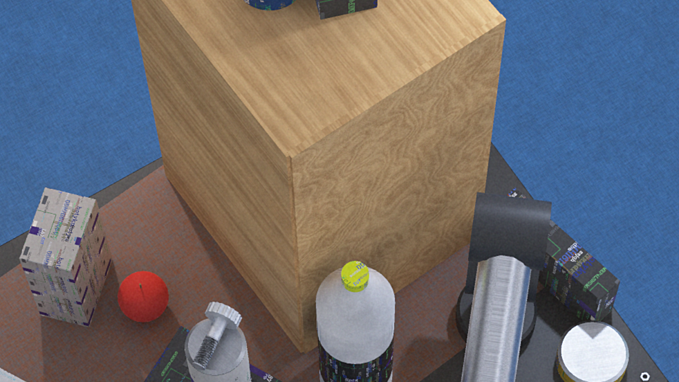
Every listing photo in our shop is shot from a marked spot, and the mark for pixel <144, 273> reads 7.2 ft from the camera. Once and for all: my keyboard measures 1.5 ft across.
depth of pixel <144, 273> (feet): 7.2
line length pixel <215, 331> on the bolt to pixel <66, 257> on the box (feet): 0.8
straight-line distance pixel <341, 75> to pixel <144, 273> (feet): 1.6
